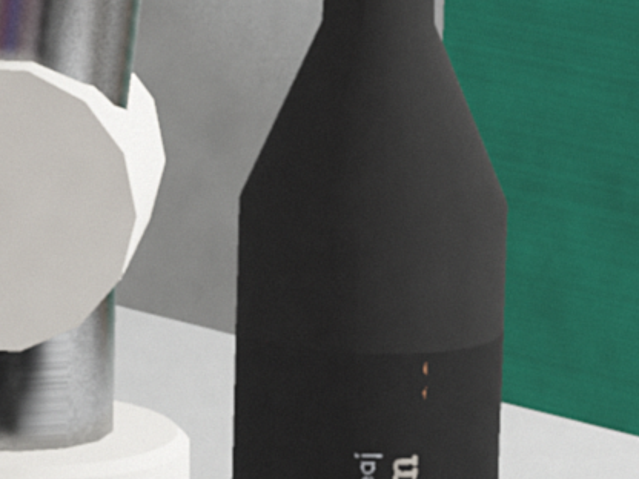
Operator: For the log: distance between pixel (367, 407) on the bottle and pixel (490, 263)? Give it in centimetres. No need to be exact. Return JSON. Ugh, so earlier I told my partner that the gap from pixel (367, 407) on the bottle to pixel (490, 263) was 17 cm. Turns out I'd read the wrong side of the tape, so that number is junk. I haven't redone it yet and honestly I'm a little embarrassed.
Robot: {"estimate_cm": 5}
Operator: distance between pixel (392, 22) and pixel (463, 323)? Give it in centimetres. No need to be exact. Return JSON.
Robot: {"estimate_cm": 9}
